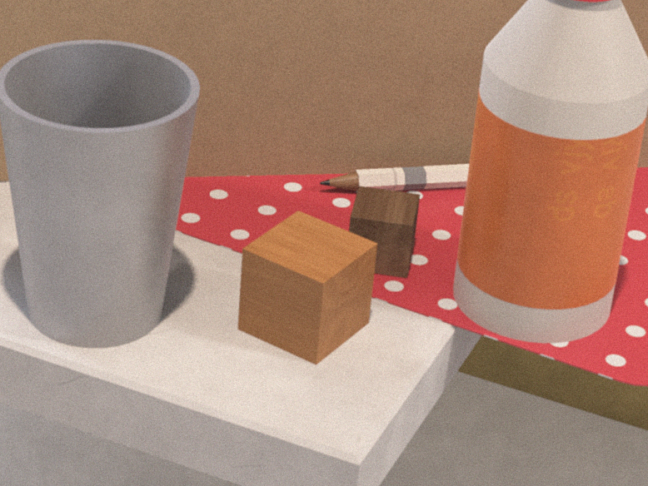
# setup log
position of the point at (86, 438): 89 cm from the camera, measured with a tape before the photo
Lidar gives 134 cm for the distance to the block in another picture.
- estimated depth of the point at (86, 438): 89 cm
